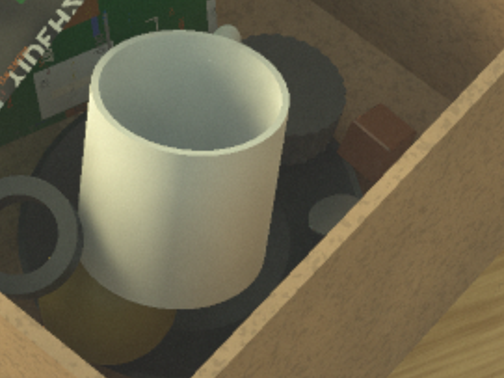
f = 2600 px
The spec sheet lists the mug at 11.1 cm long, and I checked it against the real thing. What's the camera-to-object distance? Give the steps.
True size = 11.1 cm (from the question)
Endpoints: (167, 308), (196, 32)
Size in pixels = √((196 - 167)² + (308 - 32)²) = 278 px
Depth = focal length × true size / size in pixels = 2600 × 11.1 / 278 = 103.8 cm
